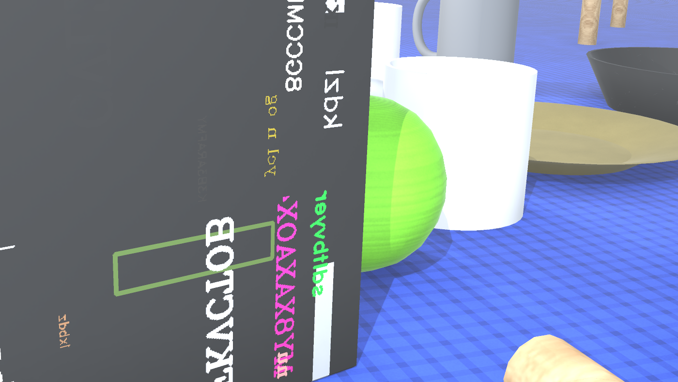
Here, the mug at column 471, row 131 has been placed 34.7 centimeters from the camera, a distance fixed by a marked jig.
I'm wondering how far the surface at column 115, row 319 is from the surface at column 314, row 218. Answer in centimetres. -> 5.5 centimeters
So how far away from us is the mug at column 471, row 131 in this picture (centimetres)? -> 34.7 centimeters
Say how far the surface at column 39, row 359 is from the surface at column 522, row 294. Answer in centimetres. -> 16.9 centimeters
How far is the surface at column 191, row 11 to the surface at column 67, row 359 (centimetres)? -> 7.7 centimeters
